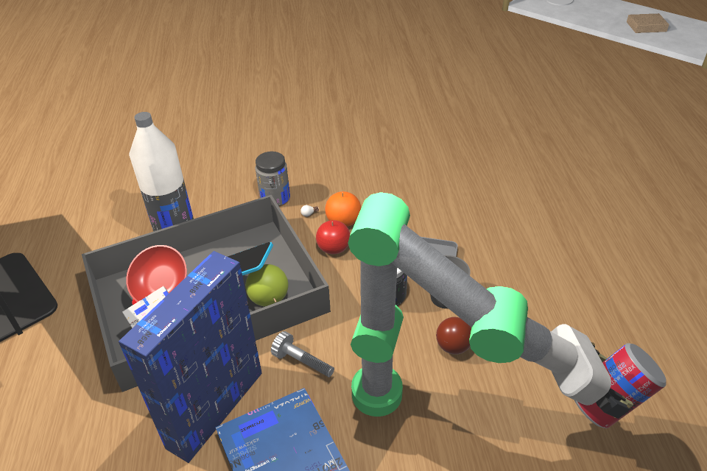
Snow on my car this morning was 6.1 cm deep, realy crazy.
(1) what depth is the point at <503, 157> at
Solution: ~160 cm
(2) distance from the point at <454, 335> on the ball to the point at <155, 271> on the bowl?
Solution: ~58.3 cm
